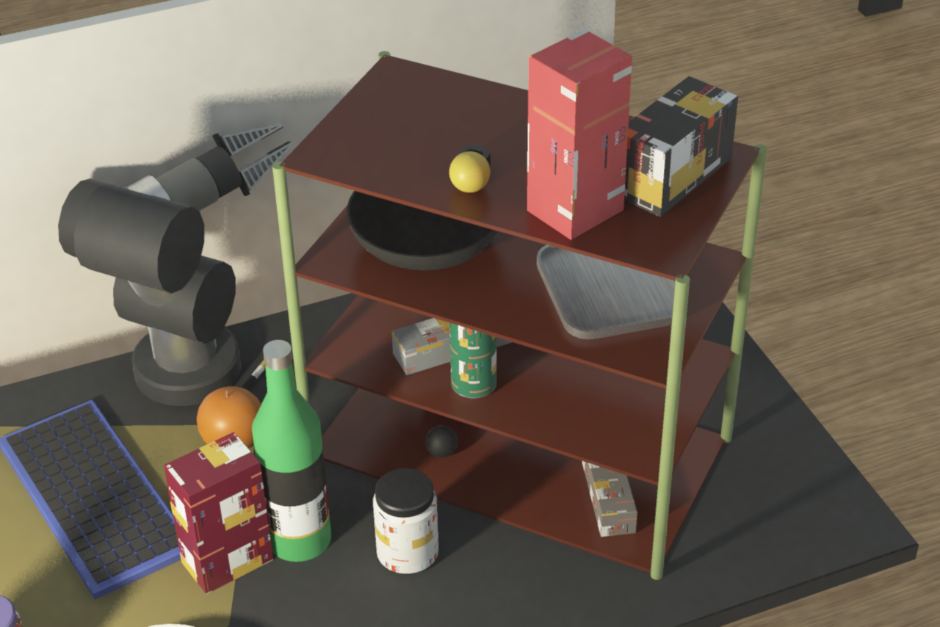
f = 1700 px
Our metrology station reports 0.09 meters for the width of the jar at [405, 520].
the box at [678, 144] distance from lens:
2.18 meters
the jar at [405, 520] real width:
0.09 meters
